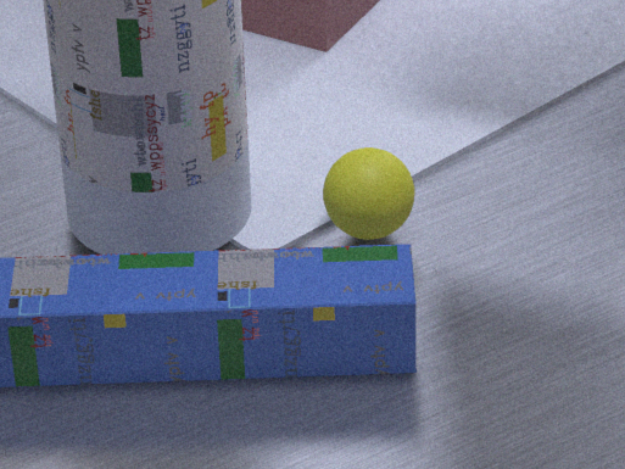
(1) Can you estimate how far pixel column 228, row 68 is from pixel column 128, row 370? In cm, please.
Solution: roughly 14.4cm
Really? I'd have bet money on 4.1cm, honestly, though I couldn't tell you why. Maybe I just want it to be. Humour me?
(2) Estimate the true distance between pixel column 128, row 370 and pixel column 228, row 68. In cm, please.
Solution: roughly 14.4cm
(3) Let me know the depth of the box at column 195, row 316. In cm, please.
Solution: roughly 99.1cm
